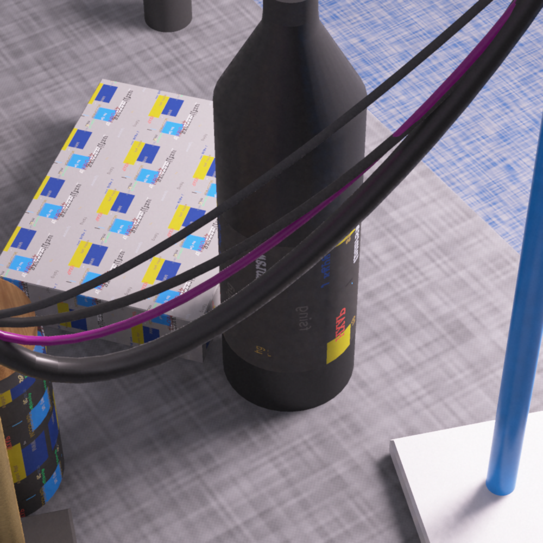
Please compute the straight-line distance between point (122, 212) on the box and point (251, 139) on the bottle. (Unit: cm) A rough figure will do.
25 centimeters
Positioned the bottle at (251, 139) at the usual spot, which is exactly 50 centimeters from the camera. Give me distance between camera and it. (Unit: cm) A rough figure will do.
50 centimeters
